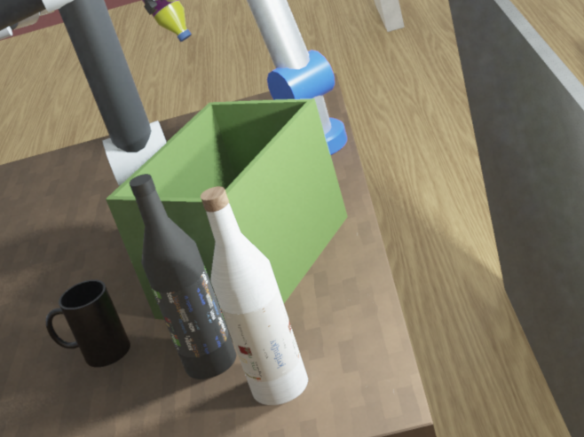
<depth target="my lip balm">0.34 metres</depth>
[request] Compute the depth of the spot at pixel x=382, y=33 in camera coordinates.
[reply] Around 4.28 metres
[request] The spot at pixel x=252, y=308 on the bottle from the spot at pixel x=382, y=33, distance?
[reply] Around 3.24 metres
